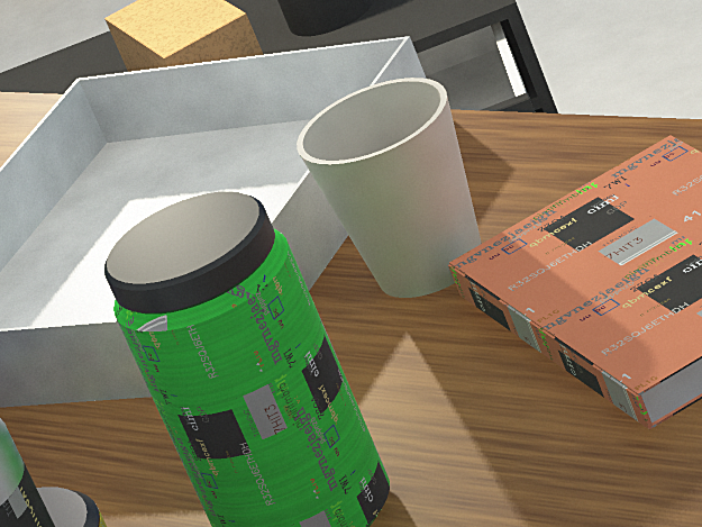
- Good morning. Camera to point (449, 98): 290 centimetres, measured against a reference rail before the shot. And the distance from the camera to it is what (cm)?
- 290 centimetres
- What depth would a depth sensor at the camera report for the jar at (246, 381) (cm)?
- 141 centimetres
